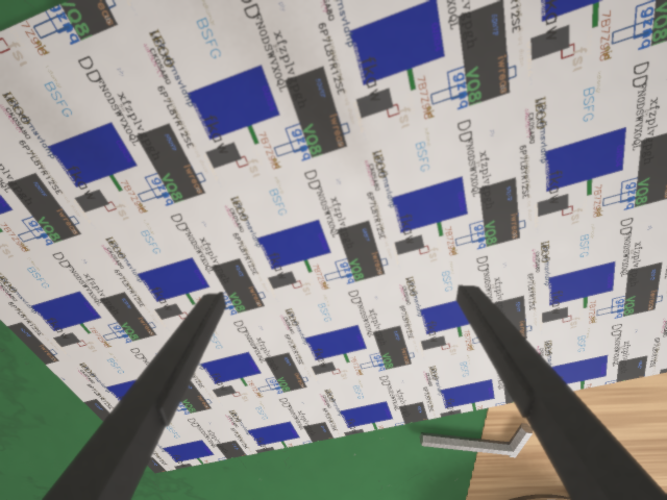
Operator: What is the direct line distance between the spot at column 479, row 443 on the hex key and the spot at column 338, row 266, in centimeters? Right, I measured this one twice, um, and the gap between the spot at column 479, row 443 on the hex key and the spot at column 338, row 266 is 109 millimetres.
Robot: 10.9 cm.
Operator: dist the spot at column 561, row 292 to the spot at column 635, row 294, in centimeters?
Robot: 2.5 cm.
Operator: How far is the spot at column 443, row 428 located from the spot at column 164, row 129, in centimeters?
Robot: 15.7 cm.
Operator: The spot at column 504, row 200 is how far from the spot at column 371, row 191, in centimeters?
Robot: 3.9 cm.
